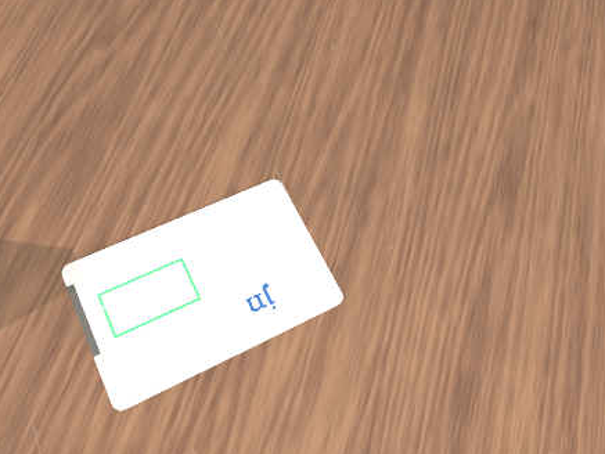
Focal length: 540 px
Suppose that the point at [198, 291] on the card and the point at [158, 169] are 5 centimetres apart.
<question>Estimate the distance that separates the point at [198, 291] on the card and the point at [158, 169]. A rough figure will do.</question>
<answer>5 centimetres</answer>
